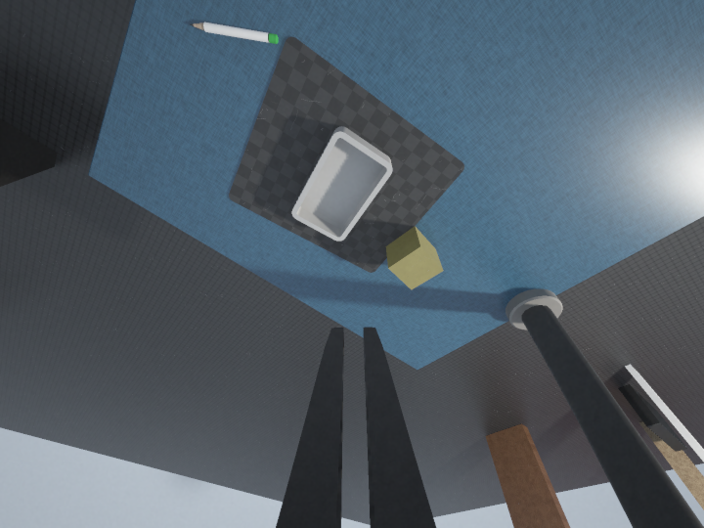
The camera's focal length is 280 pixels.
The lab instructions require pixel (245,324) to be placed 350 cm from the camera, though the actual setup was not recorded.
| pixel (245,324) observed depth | 171.3 cm |
